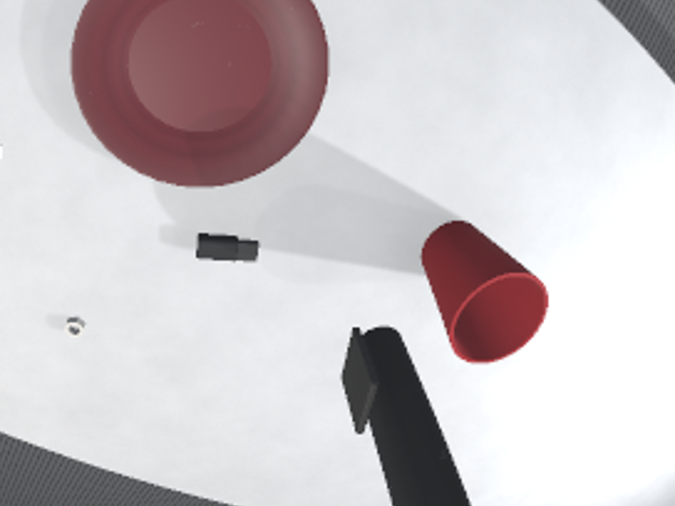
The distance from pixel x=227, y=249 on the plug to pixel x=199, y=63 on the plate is 5.6 inches.
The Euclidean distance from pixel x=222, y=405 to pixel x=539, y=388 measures 14.5 inches.
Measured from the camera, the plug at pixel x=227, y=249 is 16.4 inches away.
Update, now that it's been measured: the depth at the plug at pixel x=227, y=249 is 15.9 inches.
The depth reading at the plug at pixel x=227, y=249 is 15.9 inches.
